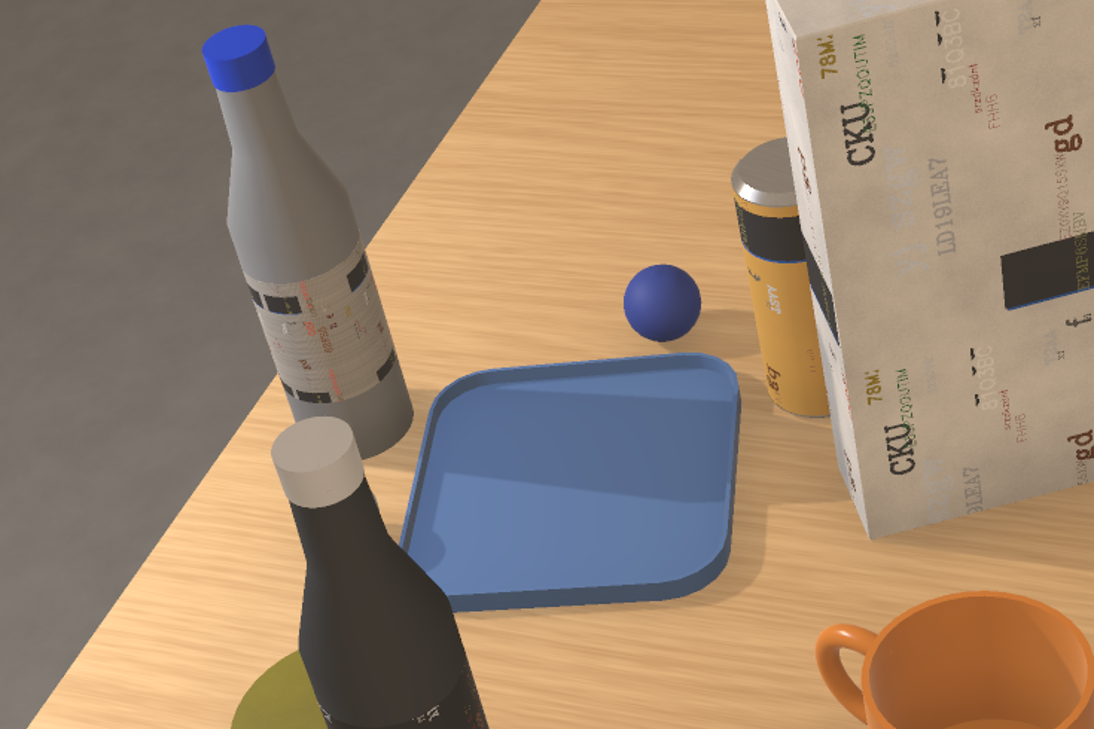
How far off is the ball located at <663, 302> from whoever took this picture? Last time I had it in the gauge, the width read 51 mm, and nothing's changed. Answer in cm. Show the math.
True size = 5.1 cm (from the question)
Edge pixels: (624, 303), (700, 303)
Size in pixels = 700 - 624 = 76 px
Focal length ≈ 2330 px
Distance from the camera = focal length * true size / size in pixels = 2330 * 5.1 / 76 = 156.4 cm
